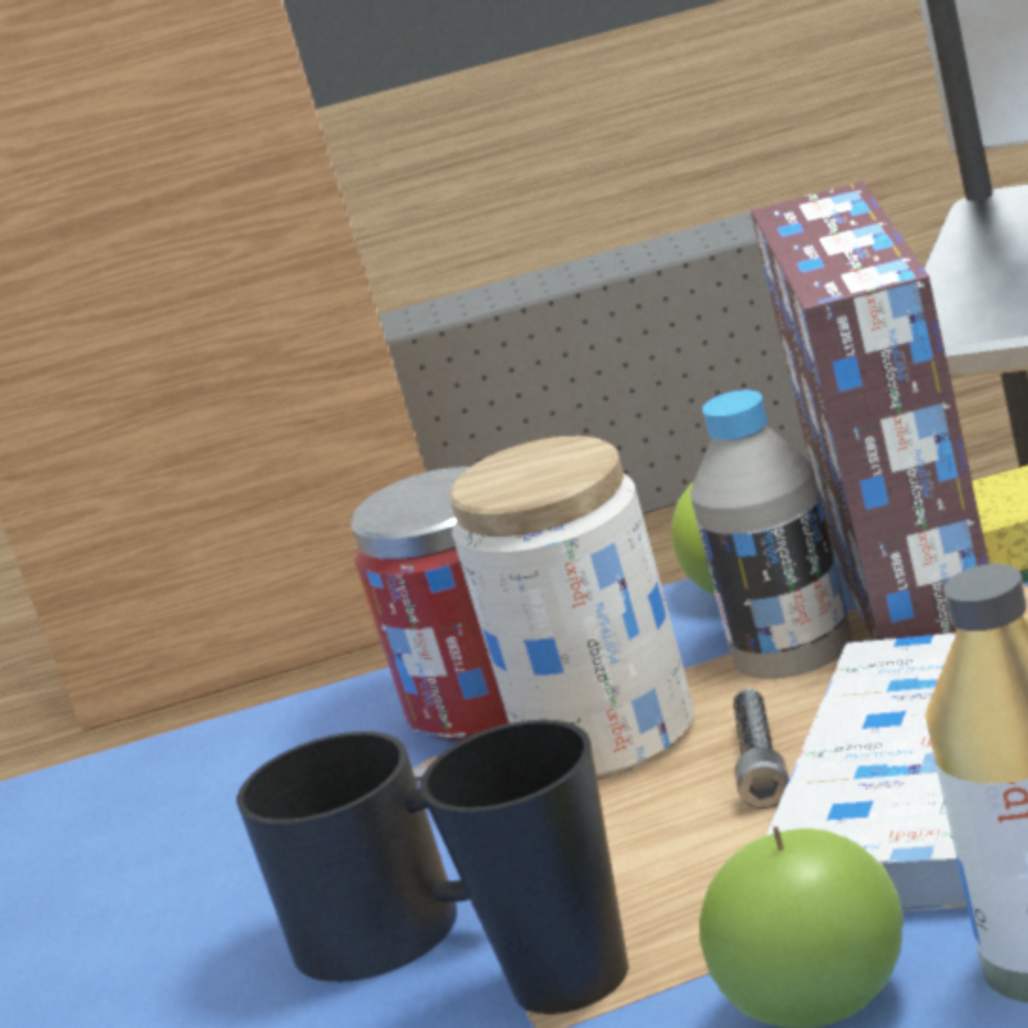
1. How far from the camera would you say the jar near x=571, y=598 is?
1.26 metres
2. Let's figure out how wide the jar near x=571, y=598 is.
0.09 metres
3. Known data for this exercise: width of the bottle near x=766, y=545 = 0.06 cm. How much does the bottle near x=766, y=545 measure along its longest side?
0.15 metres
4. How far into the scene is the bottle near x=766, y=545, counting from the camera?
1.33 metres
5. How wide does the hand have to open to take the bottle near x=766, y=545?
0.06 cm can't be right. It looks like about 0.06 metres.
